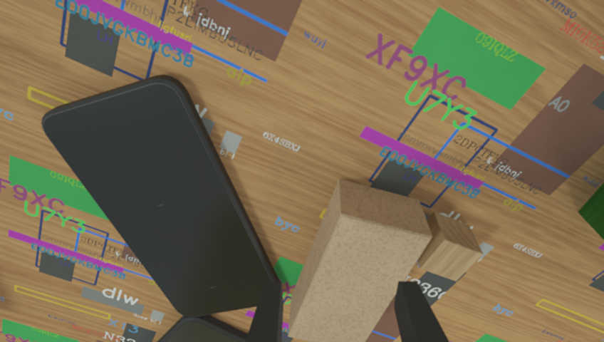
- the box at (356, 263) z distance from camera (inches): 7.1
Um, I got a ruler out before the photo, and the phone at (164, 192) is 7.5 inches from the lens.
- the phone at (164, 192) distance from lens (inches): 7.5
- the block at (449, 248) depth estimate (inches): 7.2
